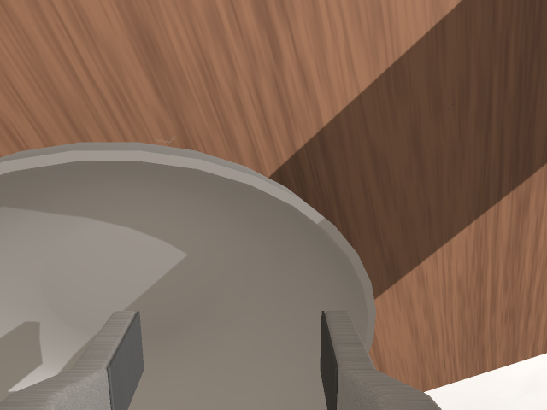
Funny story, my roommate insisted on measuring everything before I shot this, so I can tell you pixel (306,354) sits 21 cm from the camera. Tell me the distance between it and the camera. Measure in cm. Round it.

21 cm

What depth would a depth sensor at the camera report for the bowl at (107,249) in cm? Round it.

about 18 cm

